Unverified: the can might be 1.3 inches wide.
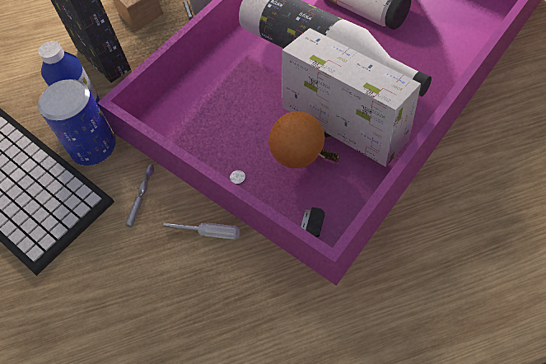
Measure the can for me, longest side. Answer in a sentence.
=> My estimate is 5 inches.
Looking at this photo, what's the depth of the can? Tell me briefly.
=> Close to 32.2 inches.
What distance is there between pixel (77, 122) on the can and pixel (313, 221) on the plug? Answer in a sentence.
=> It comes to 13 inches.
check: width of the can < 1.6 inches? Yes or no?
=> No.
